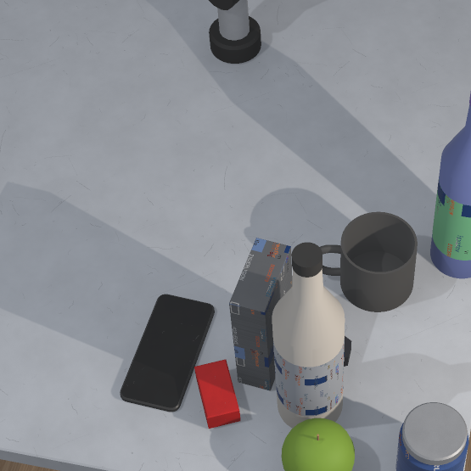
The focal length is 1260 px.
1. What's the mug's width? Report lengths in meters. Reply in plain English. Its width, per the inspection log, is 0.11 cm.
0.11 cm can't be right. It looks like about 0.11 metres.
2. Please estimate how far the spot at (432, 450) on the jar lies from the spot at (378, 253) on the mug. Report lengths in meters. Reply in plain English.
It comes to 0.33 metres.
